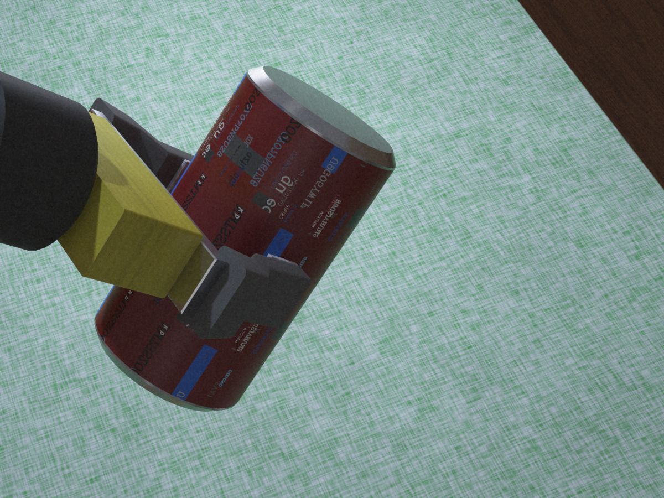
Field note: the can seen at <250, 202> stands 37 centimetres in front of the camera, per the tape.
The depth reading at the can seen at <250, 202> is 37 centimetres.
